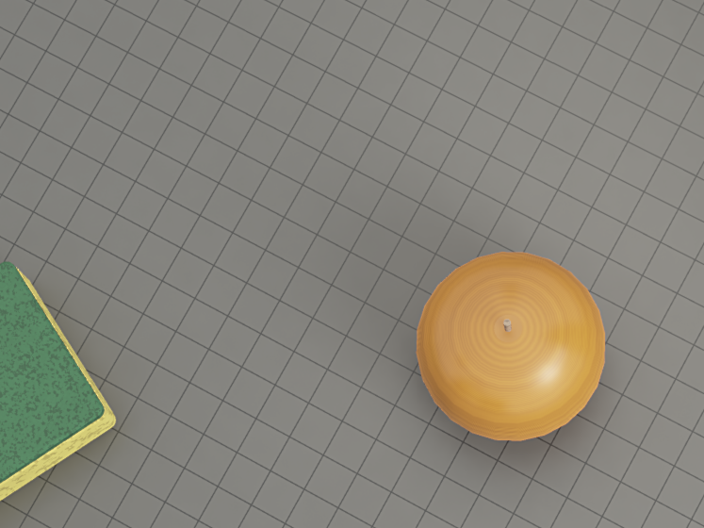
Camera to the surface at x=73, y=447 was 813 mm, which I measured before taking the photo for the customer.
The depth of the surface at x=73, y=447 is 813 mm.
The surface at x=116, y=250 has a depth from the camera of 835 mm.
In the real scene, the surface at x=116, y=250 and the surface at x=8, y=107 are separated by 66 mm, point to point.
